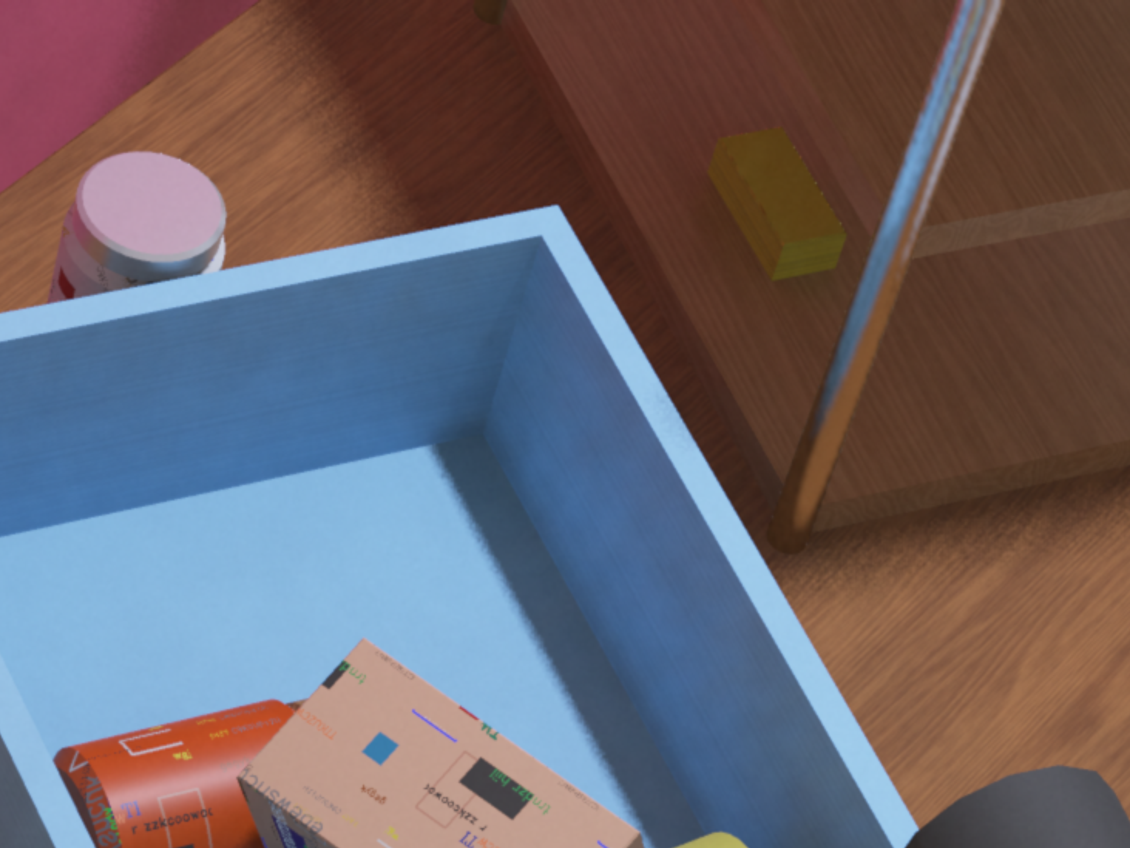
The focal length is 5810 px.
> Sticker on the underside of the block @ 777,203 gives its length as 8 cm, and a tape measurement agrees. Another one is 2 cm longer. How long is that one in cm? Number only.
10
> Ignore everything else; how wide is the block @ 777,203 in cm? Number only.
4
